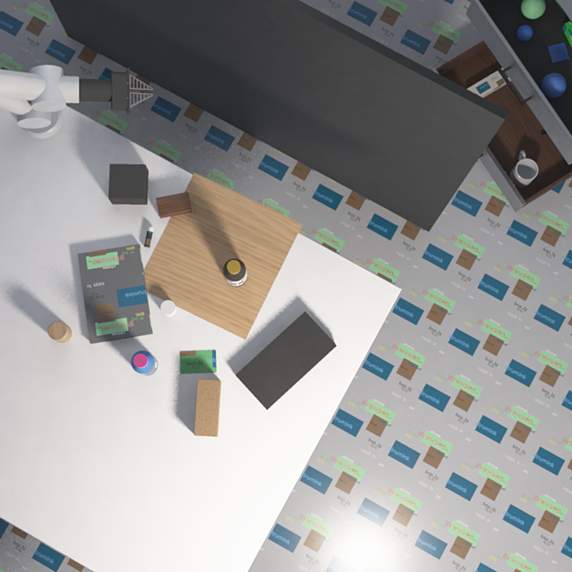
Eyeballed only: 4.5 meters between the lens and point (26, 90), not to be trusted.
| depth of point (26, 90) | 2.4 meters |
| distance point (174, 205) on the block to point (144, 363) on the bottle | 0.4 meters |
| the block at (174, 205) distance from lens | 2.5 meters |
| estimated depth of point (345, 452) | 3.2 meters |
